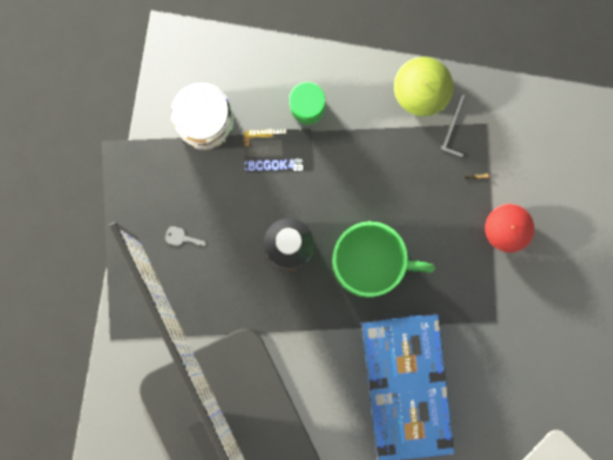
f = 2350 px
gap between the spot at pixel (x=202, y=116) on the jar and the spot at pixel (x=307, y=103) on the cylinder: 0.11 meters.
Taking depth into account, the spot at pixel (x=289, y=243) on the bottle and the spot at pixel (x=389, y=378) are 0.18 meters apart.
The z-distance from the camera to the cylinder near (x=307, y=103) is 2.37 meters.
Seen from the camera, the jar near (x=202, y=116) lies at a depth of 2.33 meters.
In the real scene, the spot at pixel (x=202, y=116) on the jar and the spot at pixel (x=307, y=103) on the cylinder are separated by 0.11 meters, point to point.
